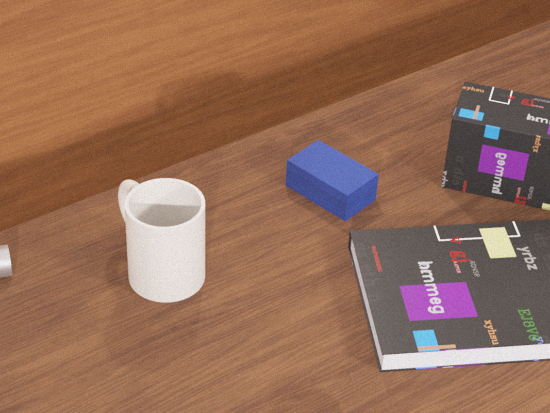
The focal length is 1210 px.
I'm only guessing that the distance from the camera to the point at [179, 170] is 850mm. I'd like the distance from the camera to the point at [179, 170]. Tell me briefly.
About 1168mm.
